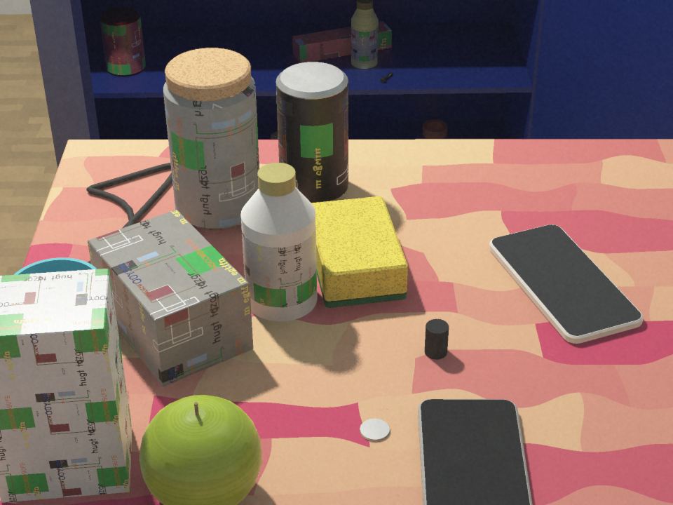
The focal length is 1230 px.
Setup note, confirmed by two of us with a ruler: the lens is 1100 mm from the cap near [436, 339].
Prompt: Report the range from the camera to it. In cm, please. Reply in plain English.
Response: The stated value is 110cm.

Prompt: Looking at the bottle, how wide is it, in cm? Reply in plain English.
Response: 6.7cm

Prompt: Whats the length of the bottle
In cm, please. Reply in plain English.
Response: 15.3cm.

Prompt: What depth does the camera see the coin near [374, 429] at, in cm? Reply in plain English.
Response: It's 103.9cm away.

